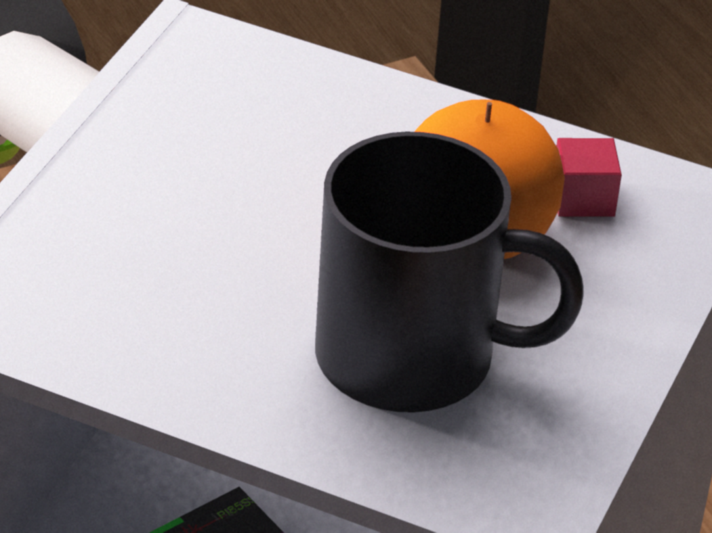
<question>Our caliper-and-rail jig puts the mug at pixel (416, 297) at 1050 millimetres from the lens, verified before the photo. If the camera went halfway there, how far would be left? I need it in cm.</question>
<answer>52.5cm</answer>
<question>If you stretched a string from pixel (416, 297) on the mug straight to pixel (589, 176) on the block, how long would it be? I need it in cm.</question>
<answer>16.8cm</answer>
